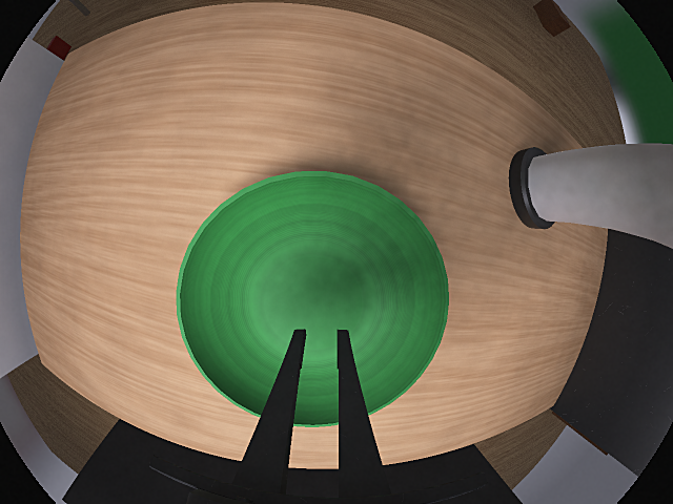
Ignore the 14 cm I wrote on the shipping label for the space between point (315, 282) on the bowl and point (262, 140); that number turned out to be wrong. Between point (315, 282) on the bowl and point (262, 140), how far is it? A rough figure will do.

11 cm

